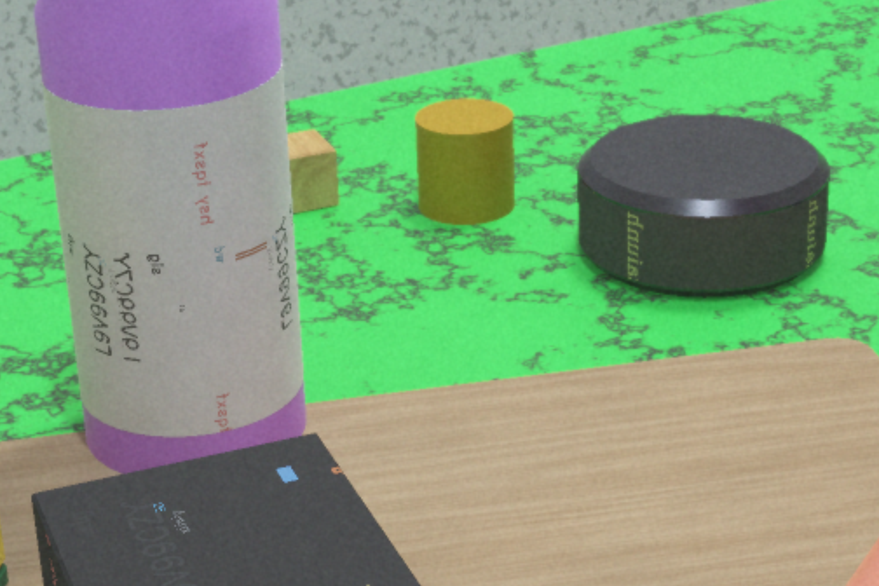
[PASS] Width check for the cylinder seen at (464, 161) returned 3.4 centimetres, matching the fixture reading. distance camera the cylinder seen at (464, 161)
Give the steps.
Actual size: about 3.4 cm (your figure)
Opposite edges: (417, 162), (513, 162)
Size in the image = 513 - 417 = 96 px
Focal length: about 2110 px
Depth = focal length * actual size / size in the image = 2110 * 3.4 / 96 = 74.7 cm
